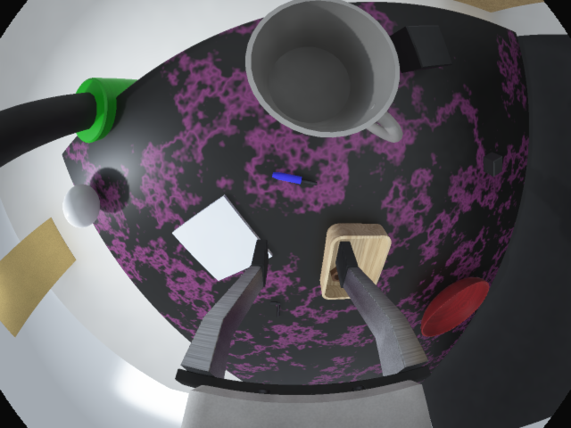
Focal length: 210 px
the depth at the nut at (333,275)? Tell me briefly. About 274mm.
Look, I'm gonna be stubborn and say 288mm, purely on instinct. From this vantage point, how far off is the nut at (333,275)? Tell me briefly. Around 274mm.
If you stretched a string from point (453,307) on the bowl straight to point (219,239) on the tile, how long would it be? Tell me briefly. I'd say 520mm.
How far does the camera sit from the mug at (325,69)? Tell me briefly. Looks like 166mm.
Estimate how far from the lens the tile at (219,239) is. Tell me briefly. The depth is 259mm.
